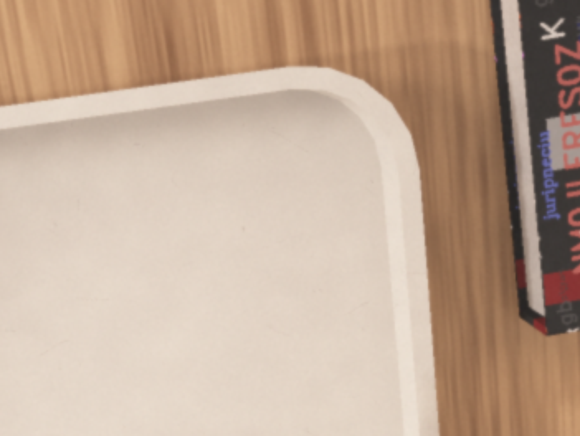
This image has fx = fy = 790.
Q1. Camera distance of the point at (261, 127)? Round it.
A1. 17 cm

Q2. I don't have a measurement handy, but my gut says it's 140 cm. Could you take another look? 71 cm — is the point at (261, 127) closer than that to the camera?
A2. Yes

